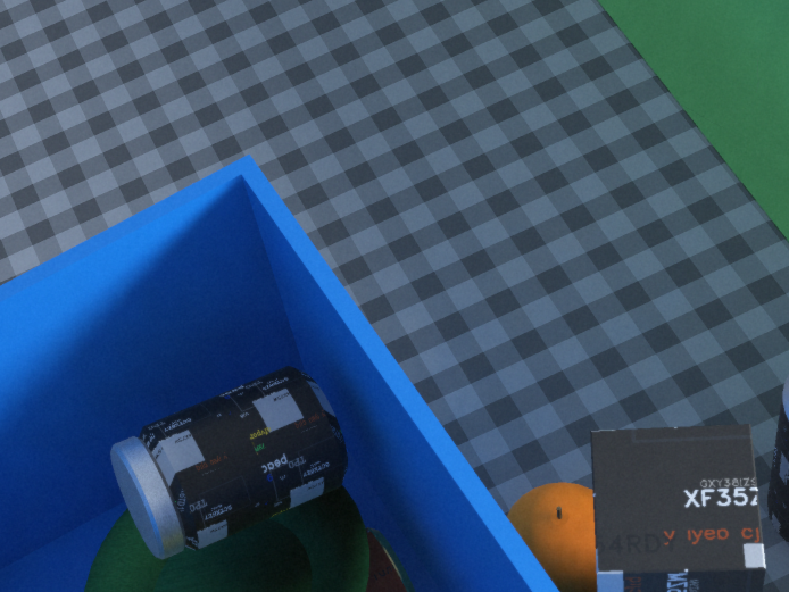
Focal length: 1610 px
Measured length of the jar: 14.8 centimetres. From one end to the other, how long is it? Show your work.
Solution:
True span = 14.8 cm (given)
Answer: 14.8 cm
